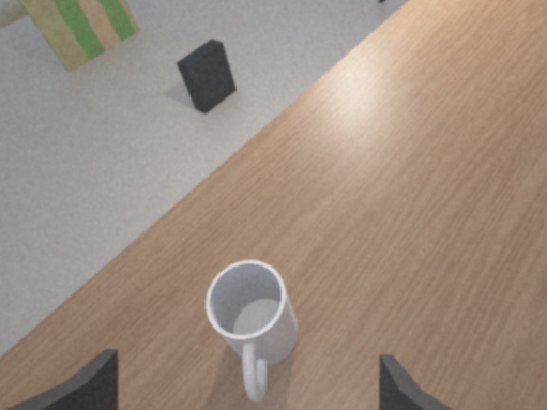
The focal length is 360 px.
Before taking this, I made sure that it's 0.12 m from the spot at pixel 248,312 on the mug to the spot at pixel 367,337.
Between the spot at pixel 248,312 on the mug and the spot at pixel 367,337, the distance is 0.12 m.
